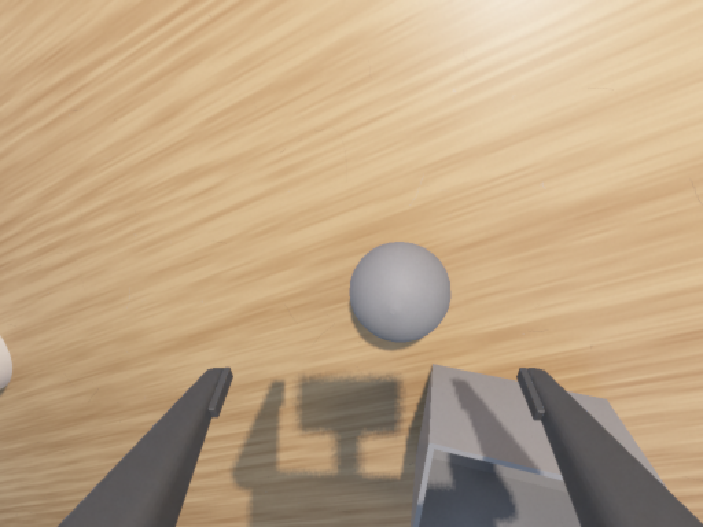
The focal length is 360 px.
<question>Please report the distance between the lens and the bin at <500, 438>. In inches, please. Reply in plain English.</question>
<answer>The z-distance from the camera to the bin at <500, 438> is 7.2 inches.</answer>
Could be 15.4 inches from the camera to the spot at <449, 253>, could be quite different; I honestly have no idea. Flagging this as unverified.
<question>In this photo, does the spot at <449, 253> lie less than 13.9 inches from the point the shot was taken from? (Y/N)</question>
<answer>Y</answer>
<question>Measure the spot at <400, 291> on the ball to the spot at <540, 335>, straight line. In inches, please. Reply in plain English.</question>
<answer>The segment joining the spot at <400, 291> on the ball and the spot at <540, 335> has a length of 4.2 inches.</answer>
